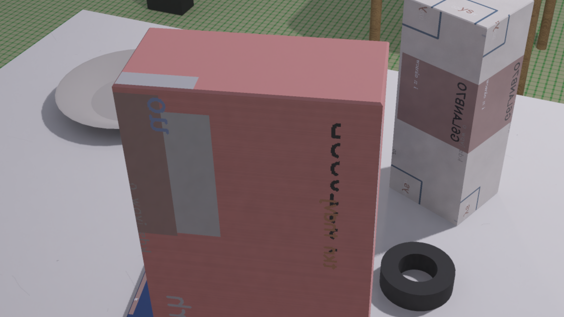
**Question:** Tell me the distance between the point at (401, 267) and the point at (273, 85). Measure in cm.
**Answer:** 43.1cm

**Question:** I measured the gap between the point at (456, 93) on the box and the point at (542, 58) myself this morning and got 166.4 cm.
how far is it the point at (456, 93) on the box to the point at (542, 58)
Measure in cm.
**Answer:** 166.4cm

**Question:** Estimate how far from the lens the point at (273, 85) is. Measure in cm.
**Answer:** 24.6cm

